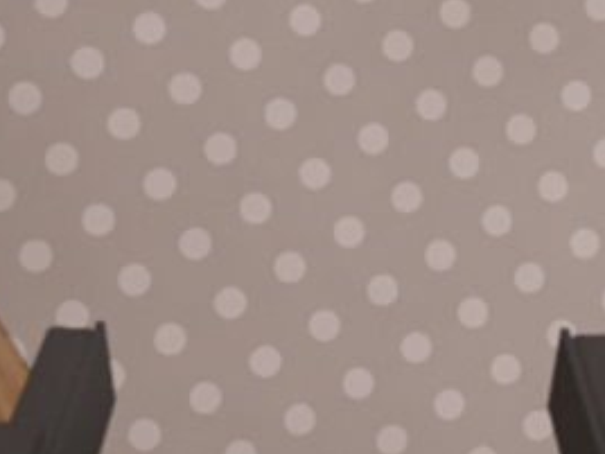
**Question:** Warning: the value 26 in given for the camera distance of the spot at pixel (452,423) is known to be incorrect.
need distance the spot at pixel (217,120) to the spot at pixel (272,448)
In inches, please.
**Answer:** 3.6

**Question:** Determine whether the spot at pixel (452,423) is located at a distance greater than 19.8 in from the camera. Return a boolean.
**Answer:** False

